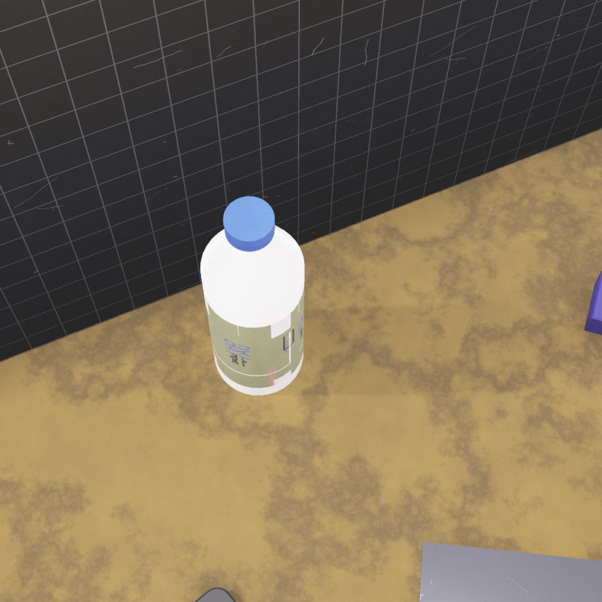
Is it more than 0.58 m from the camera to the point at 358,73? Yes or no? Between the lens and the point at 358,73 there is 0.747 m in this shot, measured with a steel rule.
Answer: Yes
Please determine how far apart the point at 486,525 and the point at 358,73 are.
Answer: 0.294 m
